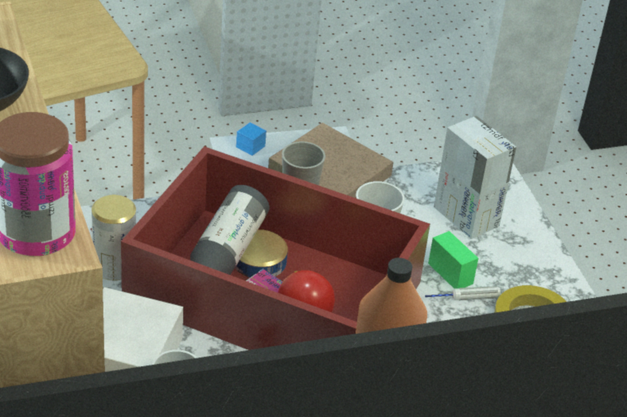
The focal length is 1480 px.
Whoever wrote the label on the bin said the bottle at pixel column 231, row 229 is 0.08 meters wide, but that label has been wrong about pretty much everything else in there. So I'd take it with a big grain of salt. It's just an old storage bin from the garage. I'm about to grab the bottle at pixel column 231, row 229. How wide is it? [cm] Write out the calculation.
Depth ≈ 222.6 cm
Endpoints: (212, 218), (250, 241)
Apparent size = sqrt((250 - 212)^2 + (241 - 218)^2) = 44 px
Actual size = depth * apparent size / focal length = 222.6 * 44 / 1480 = 6.6 cm
